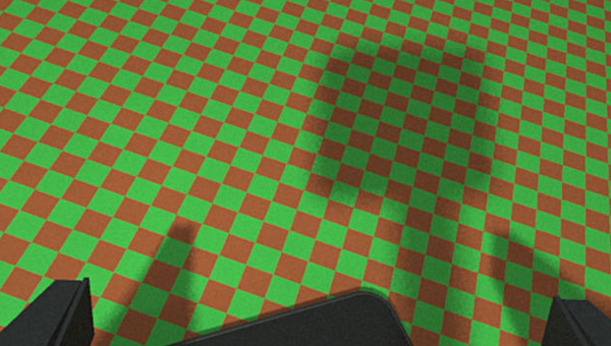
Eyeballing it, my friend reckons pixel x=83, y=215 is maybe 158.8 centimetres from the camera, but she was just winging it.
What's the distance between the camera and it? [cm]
About 22.1 centimetres
